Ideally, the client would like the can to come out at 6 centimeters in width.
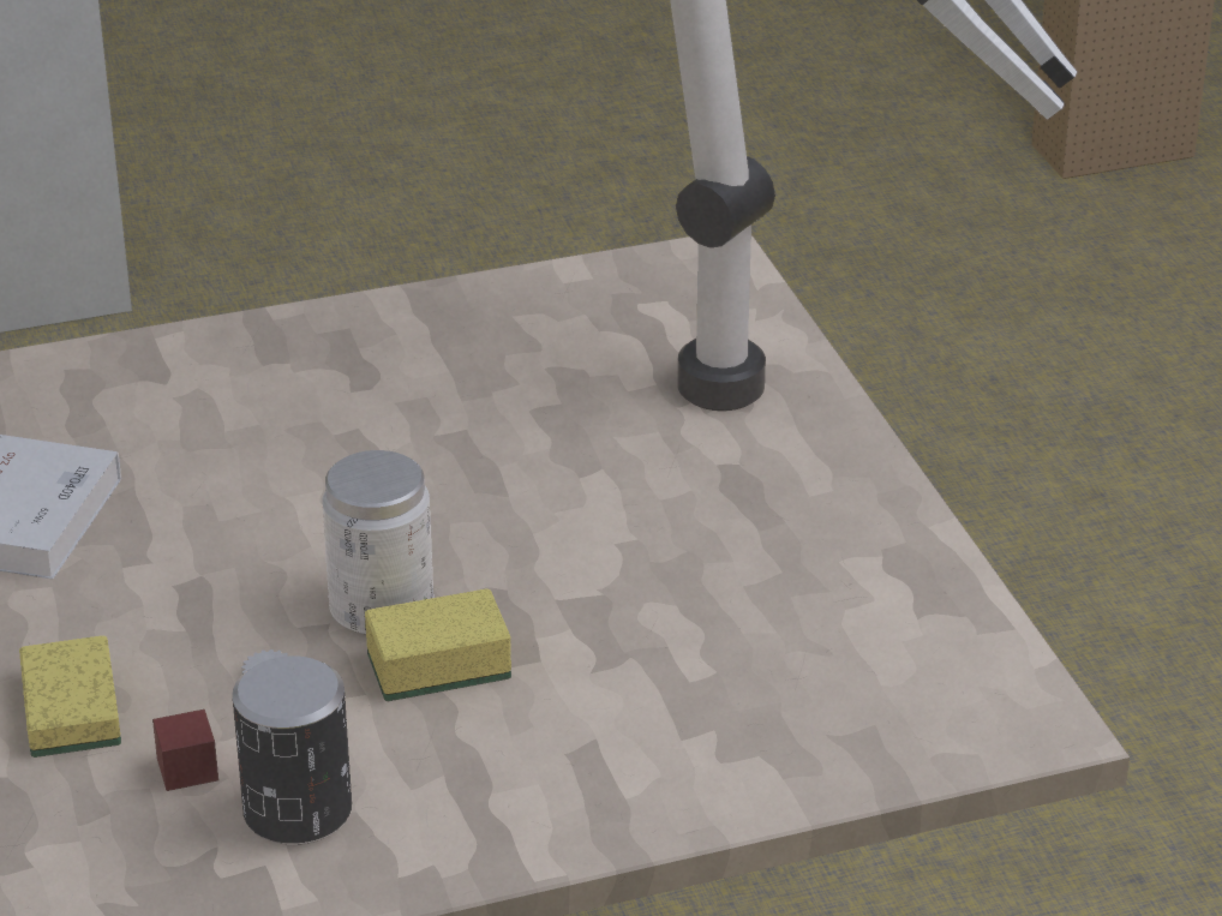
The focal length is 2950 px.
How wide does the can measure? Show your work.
Depth ≈ 195.9 cm
Opposite edges: (238, 755), (347, 745)
Apparent size = √((347 - 238)² + (755 - 745)²) = 109 px
True size = depth · apparent size / focal length = 195.9 · 109 / 2950 = 7.2 cm
